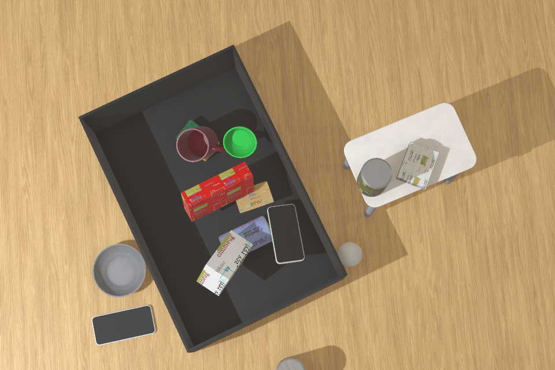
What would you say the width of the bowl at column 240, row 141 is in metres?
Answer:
0.08 meters
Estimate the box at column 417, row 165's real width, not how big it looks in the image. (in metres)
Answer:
0.07 meters
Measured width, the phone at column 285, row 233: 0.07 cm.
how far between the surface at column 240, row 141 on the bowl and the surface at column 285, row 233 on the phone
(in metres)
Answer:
0.24 meters
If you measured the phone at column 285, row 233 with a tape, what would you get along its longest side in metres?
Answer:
0.14 meters
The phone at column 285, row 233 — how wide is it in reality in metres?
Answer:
Roughly 0.07 meters. The 0.07 cm figure must have the wrong number or unit.
